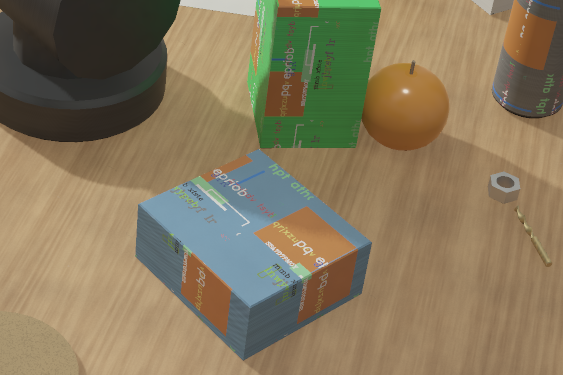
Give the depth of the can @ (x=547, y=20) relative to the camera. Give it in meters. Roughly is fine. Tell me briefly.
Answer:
Somewhere near 0.94 m.
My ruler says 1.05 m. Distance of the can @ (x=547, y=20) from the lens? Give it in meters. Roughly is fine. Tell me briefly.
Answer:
1.05 m.
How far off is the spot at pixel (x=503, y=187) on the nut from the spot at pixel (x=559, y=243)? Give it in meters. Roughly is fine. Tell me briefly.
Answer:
I get 0.06 m.
